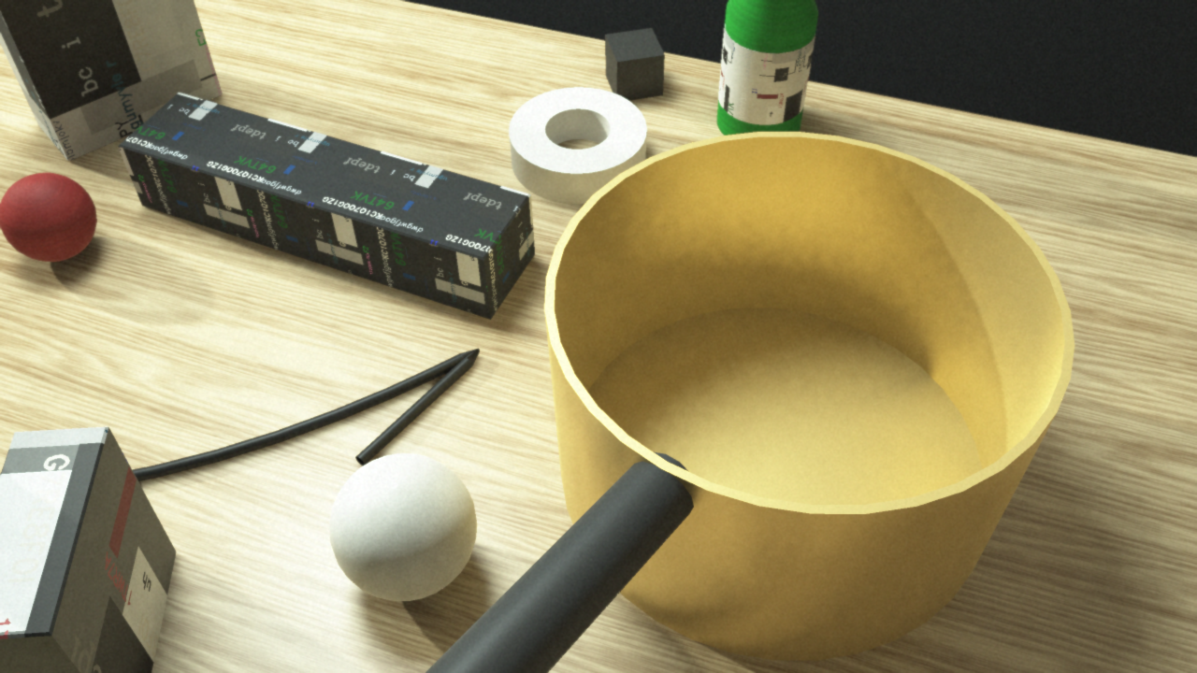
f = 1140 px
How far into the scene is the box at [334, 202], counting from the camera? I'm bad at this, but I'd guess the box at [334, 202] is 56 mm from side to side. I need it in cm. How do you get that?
Real span ≈ 5.6 cm
Opposite edges: (307, 259), (345, 141)
Apparent span = √((345 − 307)² + (259 − 141)²) = 124 px
Distance = focal length × real span / apparent span = 1140 × 5.6 / 124 = 51.5 cm
